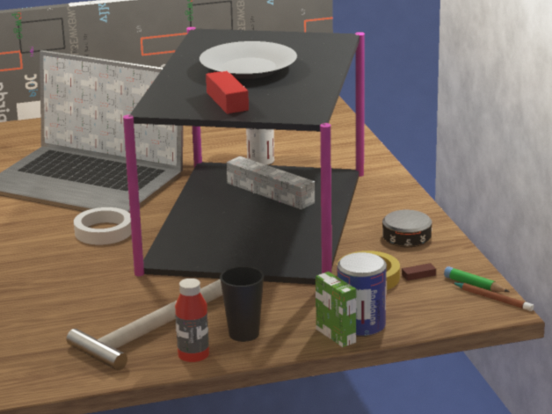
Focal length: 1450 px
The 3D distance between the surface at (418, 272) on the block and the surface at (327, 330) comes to 0.24 m.
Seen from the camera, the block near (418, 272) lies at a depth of 2.37 m.
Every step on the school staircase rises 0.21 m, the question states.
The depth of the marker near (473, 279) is 2.34 m.
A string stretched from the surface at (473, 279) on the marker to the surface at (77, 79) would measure 0.92 m.
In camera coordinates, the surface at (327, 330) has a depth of 2.2 m.
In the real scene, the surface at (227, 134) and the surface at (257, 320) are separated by 0.83 m, point to point.
